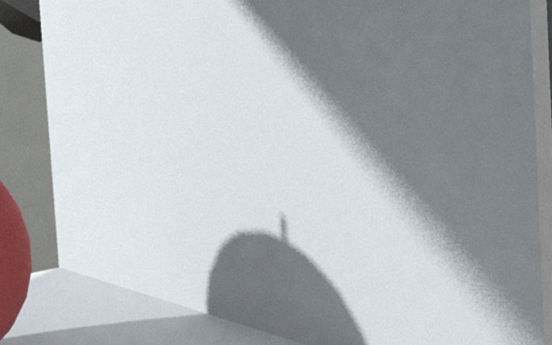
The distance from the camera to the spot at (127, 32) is 1.06 m.
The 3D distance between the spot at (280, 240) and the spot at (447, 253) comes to 0.089 m.
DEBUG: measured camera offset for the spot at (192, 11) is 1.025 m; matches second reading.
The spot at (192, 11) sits 1.025 m from the camera.
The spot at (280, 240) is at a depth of 1.005 m.
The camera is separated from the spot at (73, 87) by 1.096 m.
